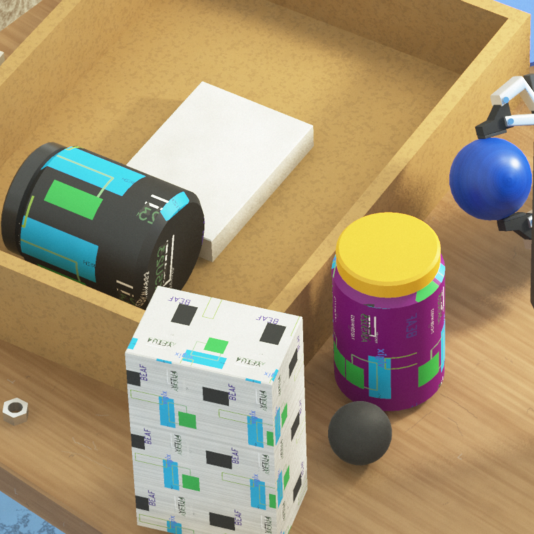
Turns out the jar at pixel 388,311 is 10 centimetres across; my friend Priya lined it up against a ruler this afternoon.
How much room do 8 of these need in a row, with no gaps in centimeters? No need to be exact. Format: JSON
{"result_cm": 80}
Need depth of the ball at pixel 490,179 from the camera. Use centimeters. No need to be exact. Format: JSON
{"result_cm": 394}
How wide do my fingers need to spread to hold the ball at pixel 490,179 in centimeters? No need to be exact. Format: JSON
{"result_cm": 7}
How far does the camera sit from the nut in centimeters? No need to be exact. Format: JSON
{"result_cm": 394}
